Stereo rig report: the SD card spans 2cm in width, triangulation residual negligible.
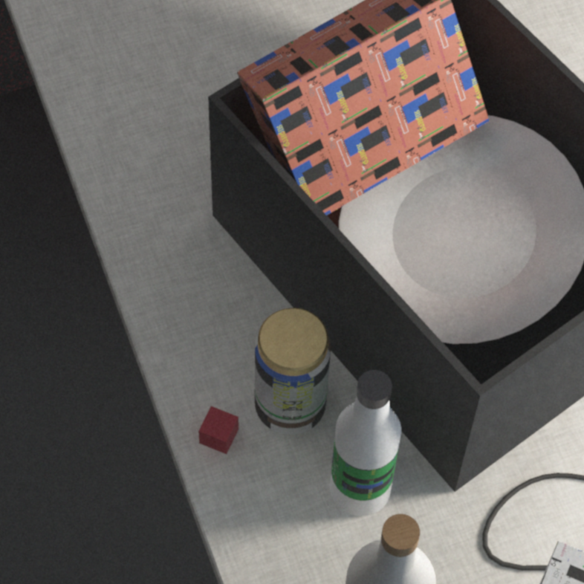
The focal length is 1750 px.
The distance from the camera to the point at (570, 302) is 183cm.
